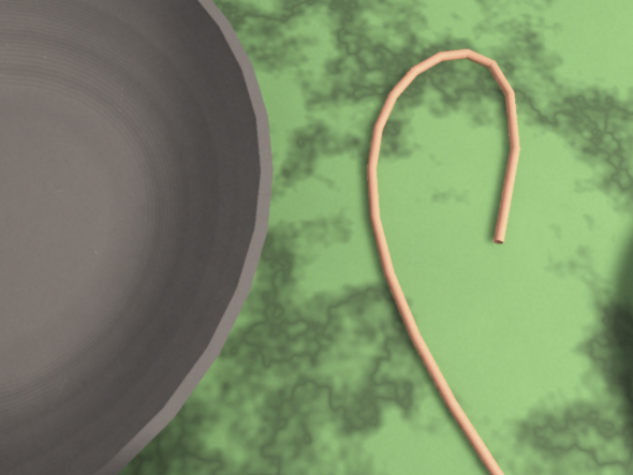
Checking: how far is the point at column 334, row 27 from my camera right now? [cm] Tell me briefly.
Estimated at 18.6 centimeters.
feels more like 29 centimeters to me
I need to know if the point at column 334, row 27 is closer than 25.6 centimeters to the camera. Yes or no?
yes
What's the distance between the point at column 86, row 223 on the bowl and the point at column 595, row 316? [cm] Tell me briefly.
roughly 15.7 centimeters
